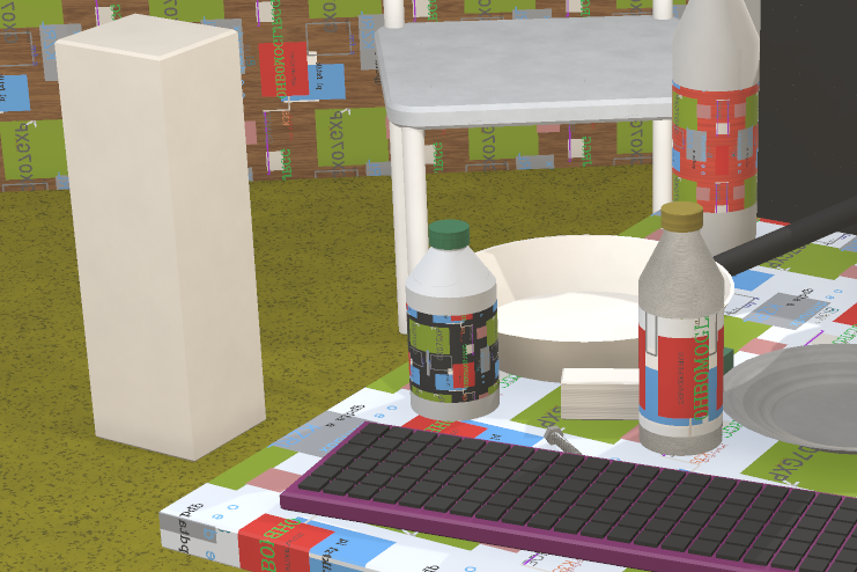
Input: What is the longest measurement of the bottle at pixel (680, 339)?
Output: Approx. 0.6 feet
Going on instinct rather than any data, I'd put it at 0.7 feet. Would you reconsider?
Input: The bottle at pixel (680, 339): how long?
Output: Approx. 0.6 feet
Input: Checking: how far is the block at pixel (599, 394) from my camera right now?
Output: Approx. 5.9 feet
